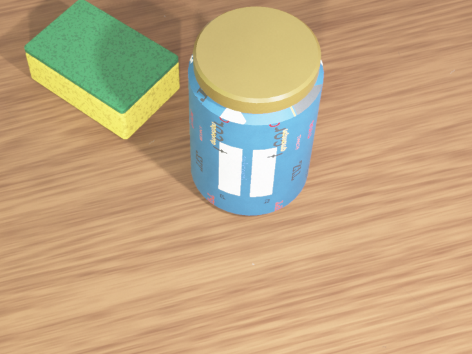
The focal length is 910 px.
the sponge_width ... 3 inches
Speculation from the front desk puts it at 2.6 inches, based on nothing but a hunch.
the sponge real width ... 3 inches
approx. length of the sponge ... 4.4 inches
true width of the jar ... 3.3 inches
